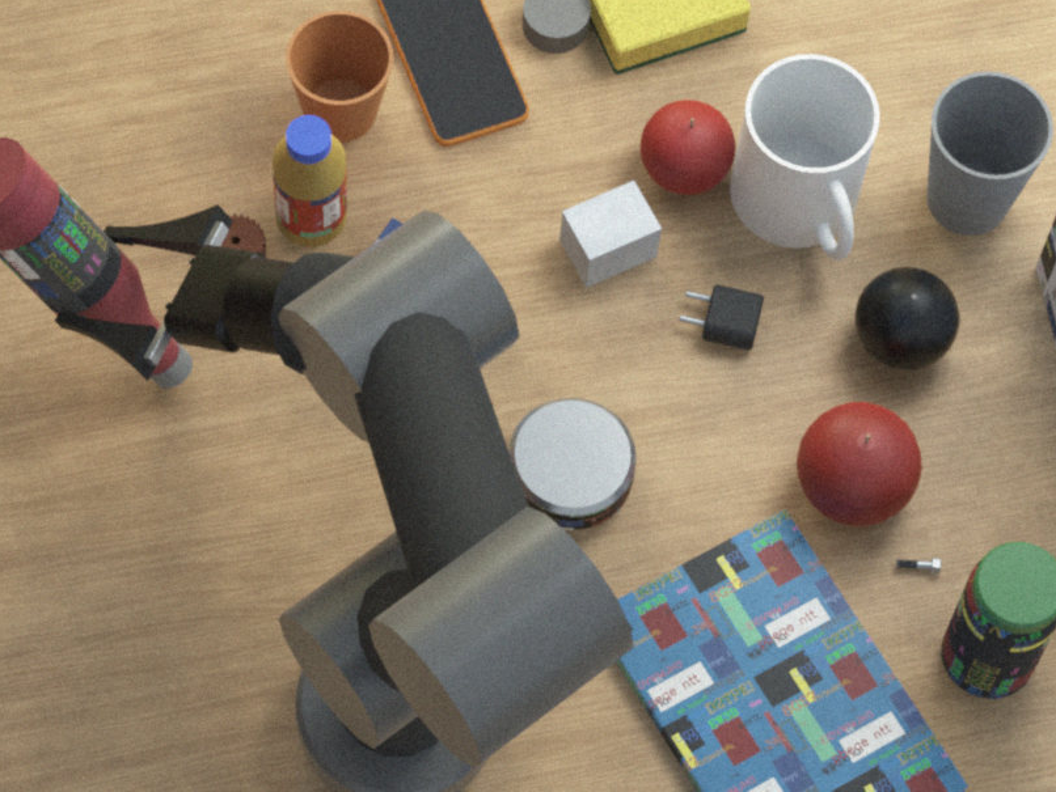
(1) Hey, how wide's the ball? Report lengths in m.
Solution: 0.07 metres
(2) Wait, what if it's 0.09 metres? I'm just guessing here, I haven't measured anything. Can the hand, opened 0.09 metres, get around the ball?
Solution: Yes
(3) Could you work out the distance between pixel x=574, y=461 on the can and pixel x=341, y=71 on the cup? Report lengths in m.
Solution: 0.34 metres
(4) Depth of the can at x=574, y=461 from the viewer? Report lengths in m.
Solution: 2.36 metres
